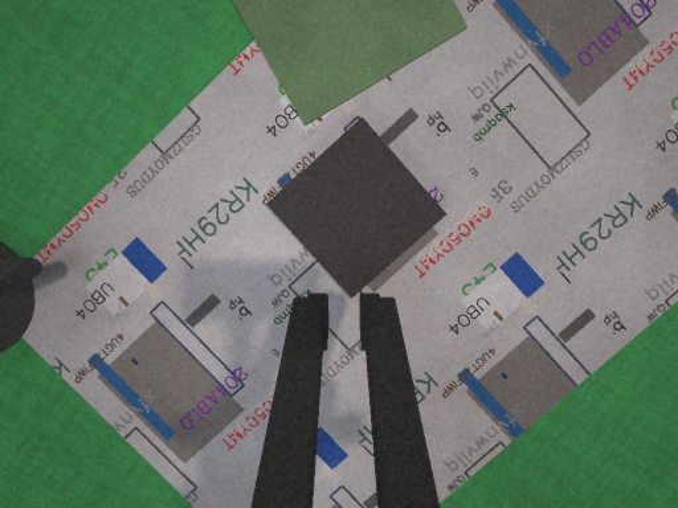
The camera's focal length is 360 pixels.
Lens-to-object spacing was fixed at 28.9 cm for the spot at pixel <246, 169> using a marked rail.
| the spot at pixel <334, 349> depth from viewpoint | 30 cm |
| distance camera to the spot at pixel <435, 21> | 27.6 cm |
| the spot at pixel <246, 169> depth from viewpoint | 28.9 cm |
